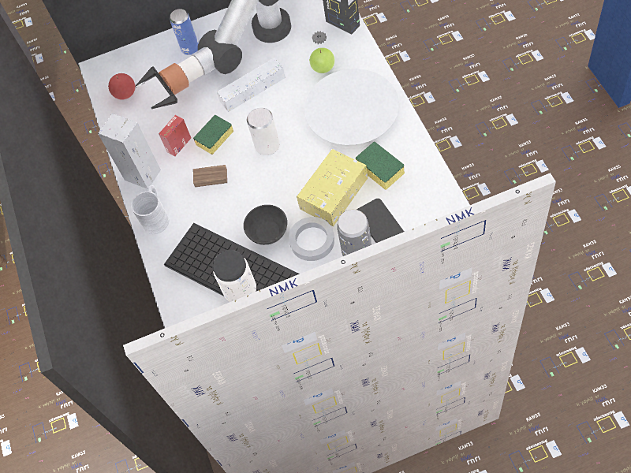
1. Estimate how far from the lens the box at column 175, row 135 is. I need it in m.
2.19m
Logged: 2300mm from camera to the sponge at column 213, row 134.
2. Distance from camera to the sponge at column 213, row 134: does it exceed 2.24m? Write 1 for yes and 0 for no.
1
